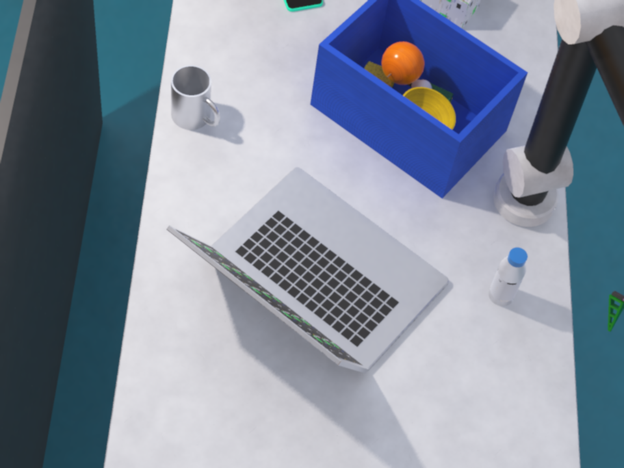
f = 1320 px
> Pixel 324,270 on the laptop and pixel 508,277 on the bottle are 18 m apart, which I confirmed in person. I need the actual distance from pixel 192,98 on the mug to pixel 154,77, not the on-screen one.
Around 1.04 m
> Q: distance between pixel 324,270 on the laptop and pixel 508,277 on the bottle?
I think there's been a mix-up: it looks like 0.3 m, not 18 m.
